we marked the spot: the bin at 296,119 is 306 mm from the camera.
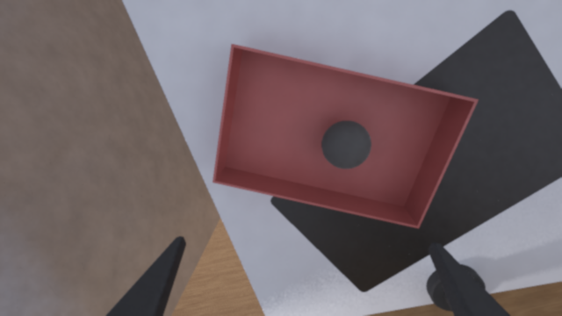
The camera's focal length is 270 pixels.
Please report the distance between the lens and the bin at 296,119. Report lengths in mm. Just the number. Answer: 306
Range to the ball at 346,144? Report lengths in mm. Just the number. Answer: 261
